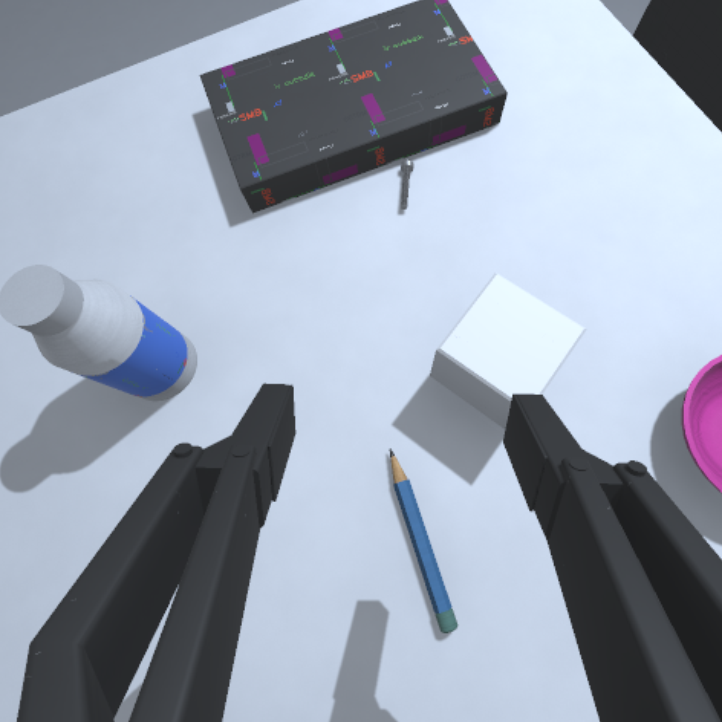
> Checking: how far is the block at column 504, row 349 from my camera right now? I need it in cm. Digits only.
23.3
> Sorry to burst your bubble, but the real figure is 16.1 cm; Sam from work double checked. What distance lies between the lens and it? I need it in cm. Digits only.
16.1
